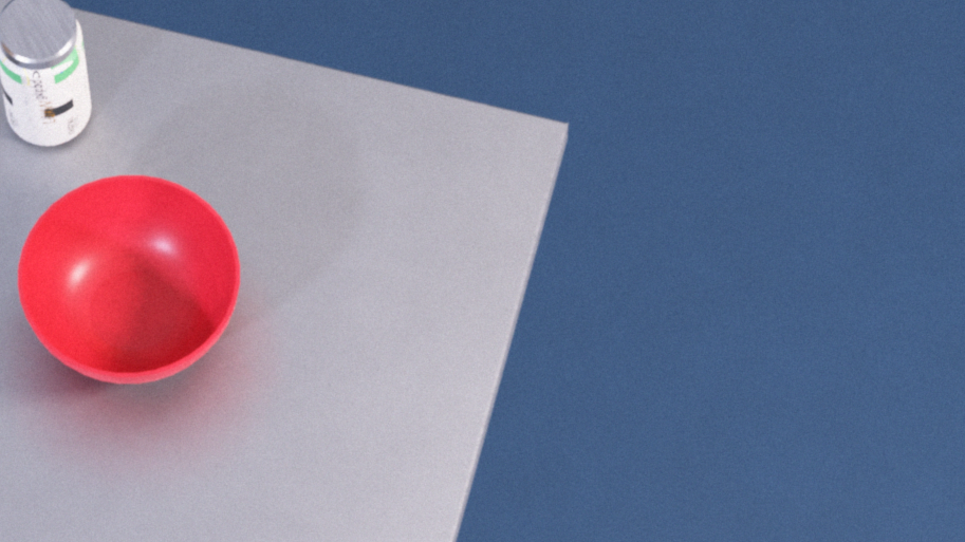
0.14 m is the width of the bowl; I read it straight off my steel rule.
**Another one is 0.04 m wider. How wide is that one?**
That would be 0.18 m.

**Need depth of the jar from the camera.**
3 m.

